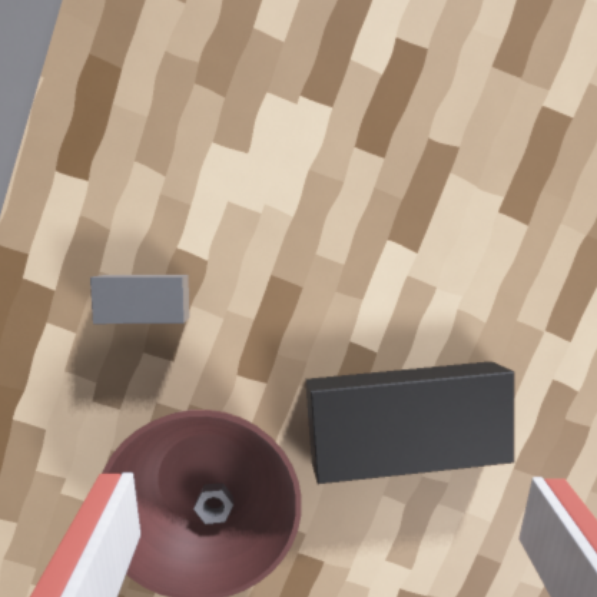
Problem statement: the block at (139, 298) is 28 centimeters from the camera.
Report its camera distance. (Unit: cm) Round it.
28 centimeters
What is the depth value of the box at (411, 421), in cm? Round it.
30 centimeters
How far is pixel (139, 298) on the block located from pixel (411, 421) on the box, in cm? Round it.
17 centimeters
